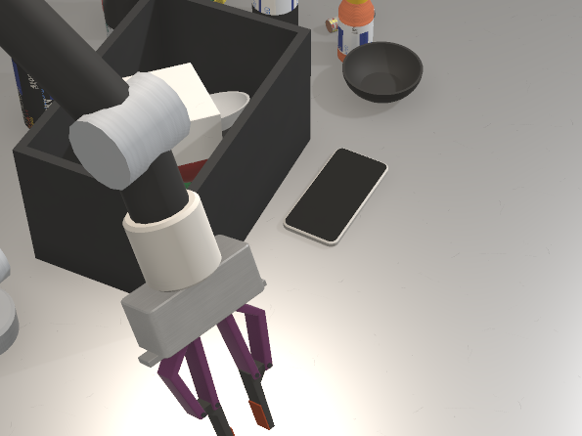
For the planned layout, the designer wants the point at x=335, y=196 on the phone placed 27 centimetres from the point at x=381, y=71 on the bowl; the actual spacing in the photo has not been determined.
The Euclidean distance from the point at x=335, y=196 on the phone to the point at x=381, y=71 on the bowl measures 22.8 centimetres.
